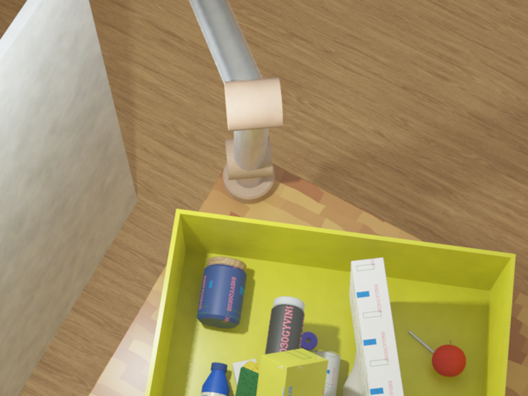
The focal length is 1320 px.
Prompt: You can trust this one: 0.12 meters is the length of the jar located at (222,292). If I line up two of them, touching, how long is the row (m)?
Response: 0.24

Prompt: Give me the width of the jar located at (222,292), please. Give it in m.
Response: 0.07

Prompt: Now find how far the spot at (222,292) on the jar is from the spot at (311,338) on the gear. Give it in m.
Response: 0.17

